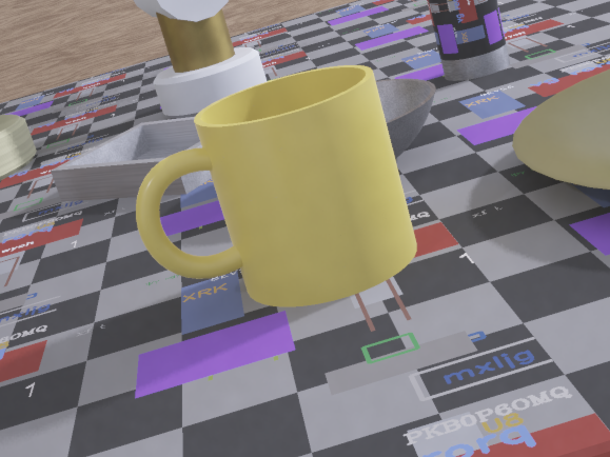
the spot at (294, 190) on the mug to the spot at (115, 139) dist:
36 centimetres
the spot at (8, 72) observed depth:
268 centimetres
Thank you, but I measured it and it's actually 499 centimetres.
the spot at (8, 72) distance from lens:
499 centimetres
